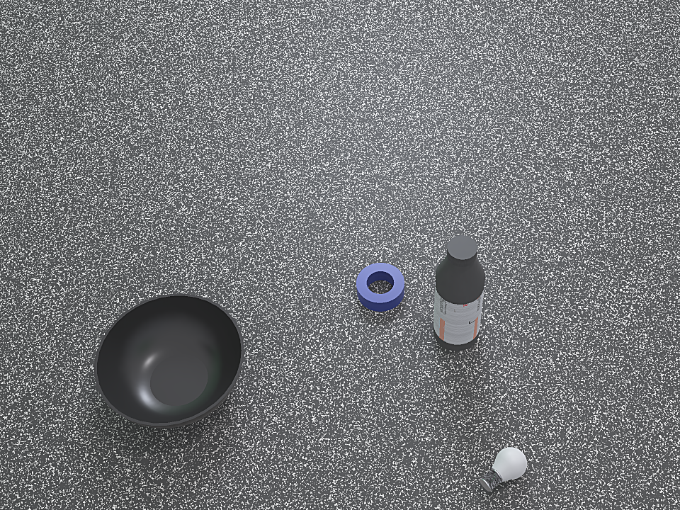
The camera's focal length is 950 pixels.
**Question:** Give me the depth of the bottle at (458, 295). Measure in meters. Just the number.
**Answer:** 0.975

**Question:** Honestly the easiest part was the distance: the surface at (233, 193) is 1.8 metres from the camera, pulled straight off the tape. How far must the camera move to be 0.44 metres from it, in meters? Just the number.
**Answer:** 1.36

